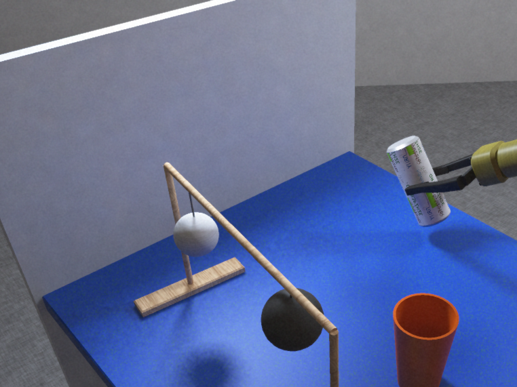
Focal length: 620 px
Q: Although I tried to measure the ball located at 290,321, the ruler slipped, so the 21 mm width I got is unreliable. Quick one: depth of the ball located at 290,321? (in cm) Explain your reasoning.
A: Actual span ≈ 5.9 cm
Opposite edges: (265, 302), (308, 346)
Span in the image = √((308 − 265)² + (346 − 302)²) = 62 px
Distance = focal length × actual span / span in the image = 620 × 5.9 / 62 = 59.0 cm
